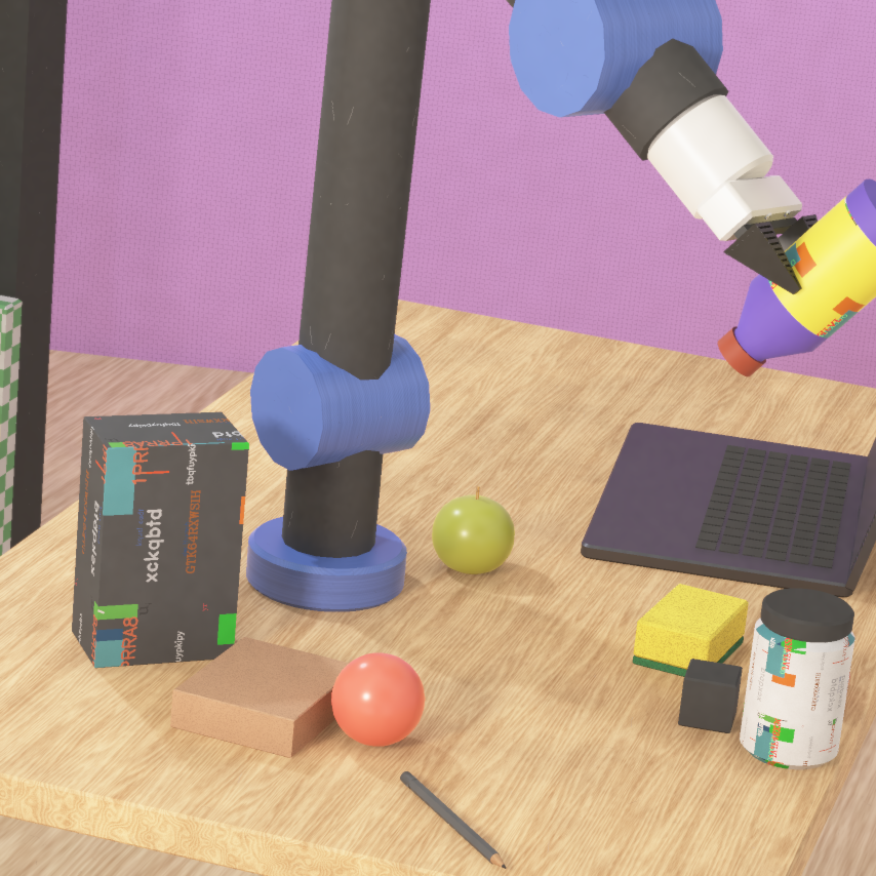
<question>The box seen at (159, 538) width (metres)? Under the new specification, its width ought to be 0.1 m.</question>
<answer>Roughly 0.11 m</answer>
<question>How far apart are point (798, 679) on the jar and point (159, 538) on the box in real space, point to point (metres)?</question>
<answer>Roughly 0.45 m</answer>
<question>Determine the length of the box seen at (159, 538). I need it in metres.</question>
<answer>Roughly 0.18 m</answer>
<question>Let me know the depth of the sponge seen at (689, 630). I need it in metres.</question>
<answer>Roughly 2.16 m</answer>
